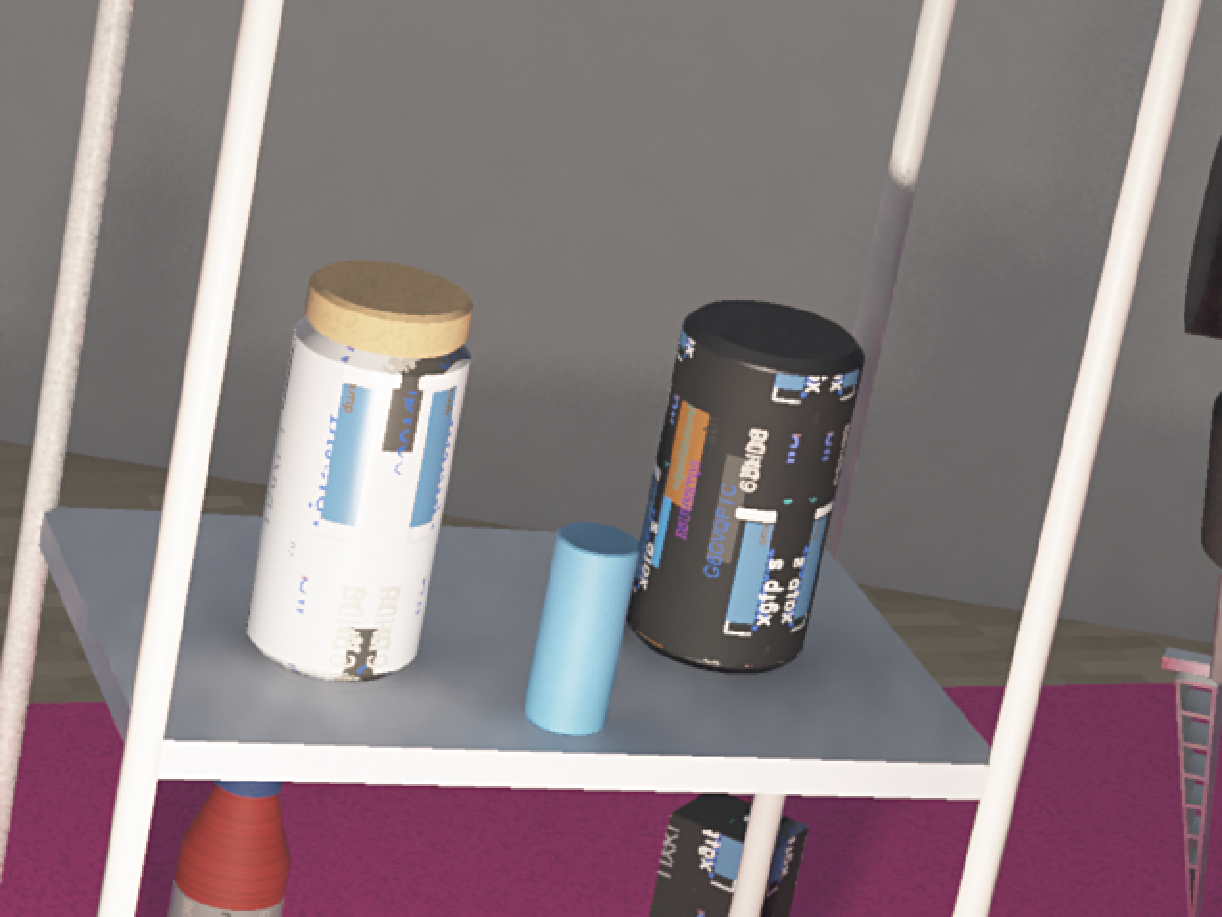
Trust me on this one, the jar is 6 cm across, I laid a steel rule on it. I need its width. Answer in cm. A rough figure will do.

6 cm

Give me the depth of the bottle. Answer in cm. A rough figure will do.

181 cm

